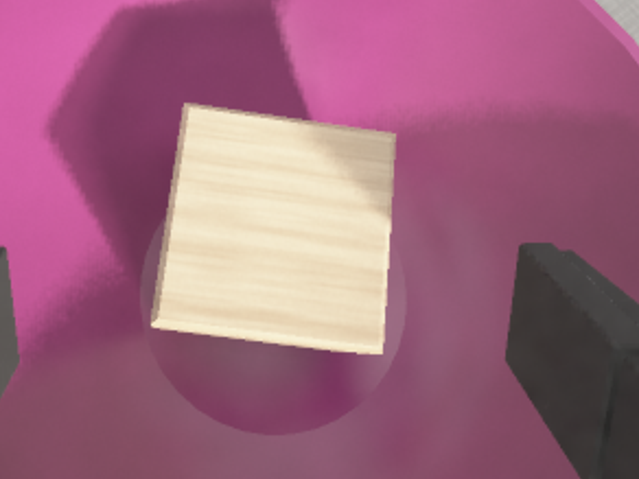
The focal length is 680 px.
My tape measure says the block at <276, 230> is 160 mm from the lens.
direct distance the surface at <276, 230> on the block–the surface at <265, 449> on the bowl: 78 mm
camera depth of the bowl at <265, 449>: 206 mm
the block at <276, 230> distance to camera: 160 mm
